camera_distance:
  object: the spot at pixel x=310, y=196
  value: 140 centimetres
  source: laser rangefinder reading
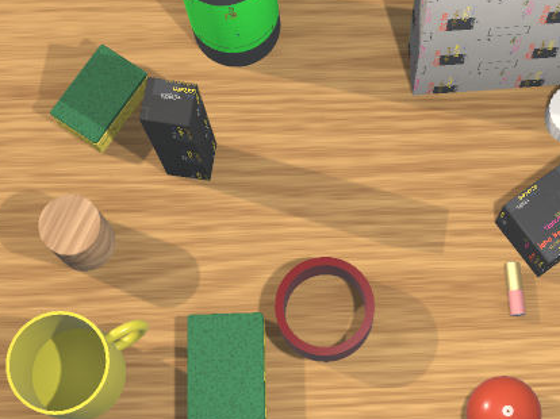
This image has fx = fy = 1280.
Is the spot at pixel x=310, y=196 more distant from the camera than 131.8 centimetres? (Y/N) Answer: Y
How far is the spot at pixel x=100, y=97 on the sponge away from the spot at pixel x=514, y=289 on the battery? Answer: around 49.1 centimetres
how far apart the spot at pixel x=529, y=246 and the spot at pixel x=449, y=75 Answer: around 20.3 centimetres
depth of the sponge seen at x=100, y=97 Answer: around 139.4 centimetres
